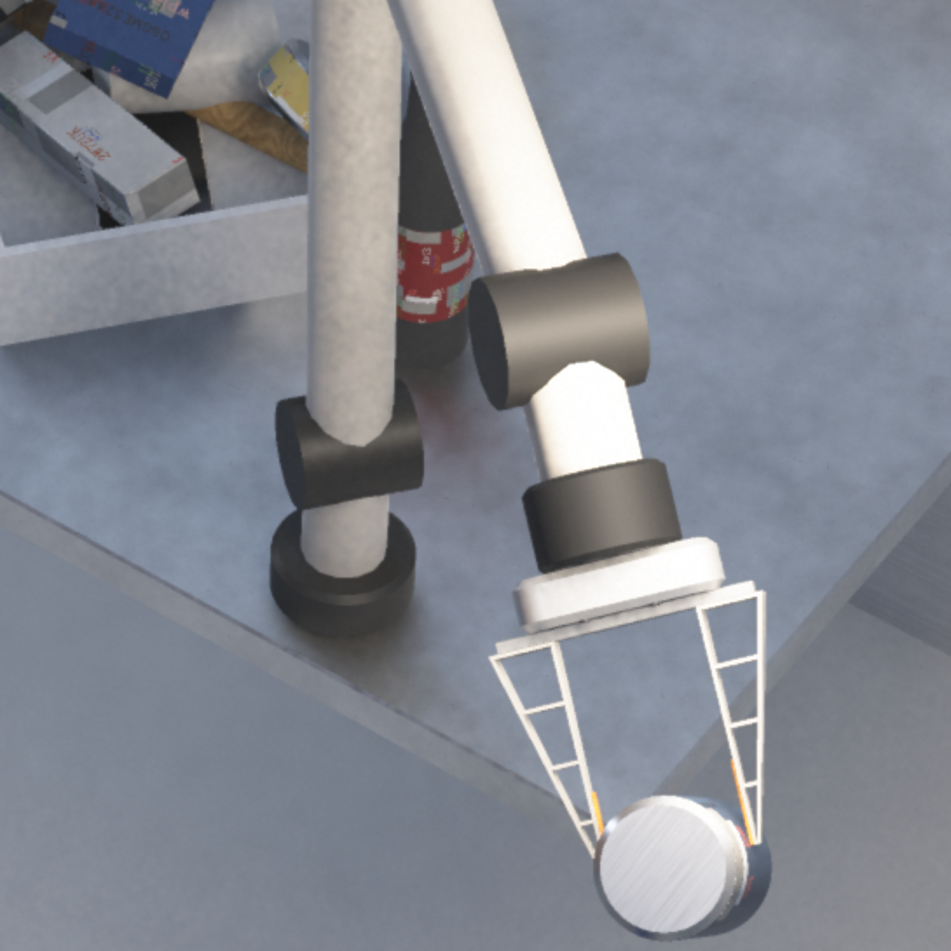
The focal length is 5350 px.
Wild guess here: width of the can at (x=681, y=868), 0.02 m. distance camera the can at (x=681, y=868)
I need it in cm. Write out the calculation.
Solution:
True size ≈ 6.5 cm
Endpoints: (683, 796), (683, 939)
Size in the image = 939 - 796 = 143 px
Distance = focal length × true size / size in the image = 5350 × 6.5 / 143 = 243.2 cm
